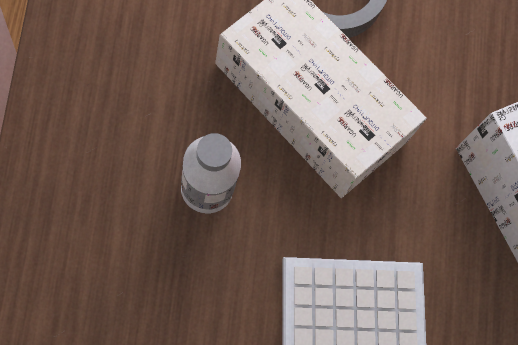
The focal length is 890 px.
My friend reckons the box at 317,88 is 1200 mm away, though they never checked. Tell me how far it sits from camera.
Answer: roughly 818 mm
